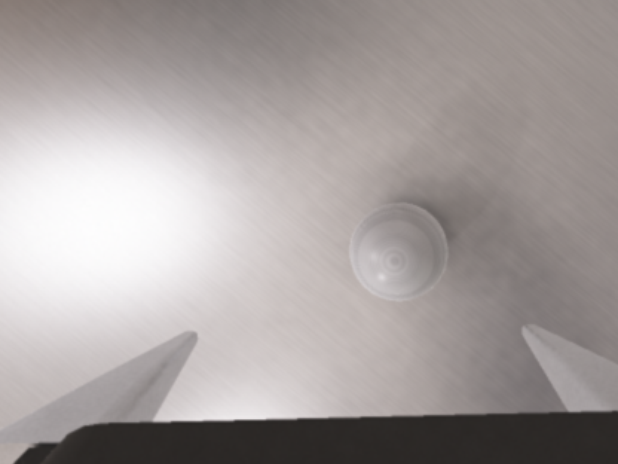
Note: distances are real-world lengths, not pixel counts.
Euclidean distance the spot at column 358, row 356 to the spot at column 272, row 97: 179mm
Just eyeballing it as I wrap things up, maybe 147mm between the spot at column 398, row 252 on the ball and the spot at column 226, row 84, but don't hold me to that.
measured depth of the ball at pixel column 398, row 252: 223mm
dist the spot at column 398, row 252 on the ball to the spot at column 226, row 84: 161mm
